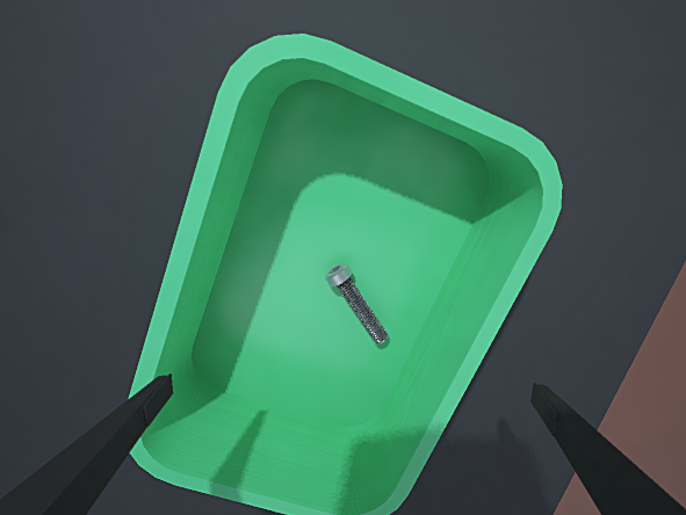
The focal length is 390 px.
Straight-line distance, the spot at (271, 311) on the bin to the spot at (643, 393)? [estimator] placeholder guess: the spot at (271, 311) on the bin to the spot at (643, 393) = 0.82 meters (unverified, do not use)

1.21 meters

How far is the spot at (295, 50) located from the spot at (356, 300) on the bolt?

0.109 meters

